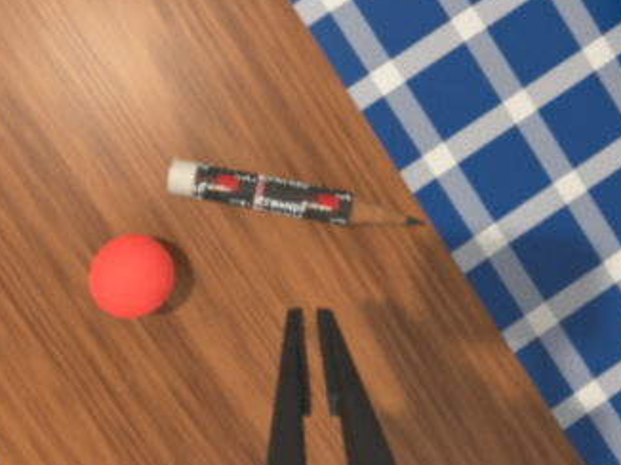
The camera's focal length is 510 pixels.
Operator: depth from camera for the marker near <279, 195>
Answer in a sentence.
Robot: The camera is separated from the marker near <279, 195> by 25cm.
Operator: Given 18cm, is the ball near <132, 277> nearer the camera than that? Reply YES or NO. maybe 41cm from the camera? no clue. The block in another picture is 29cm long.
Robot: NO.
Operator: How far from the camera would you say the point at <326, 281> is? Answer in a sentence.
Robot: The depth of the point at <326, 281> is 28cm.
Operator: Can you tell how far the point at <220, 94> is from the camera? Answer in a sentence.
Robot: The range from the camera to the point at <220, 94> is 26cm.
